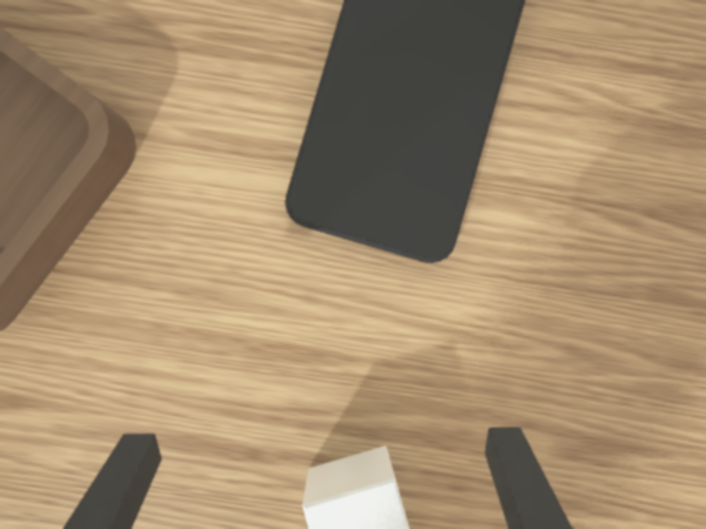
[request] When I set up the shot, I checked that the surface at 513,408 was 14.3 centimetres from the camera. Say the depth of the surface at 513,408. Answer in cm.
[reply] 14.3 centimetres.
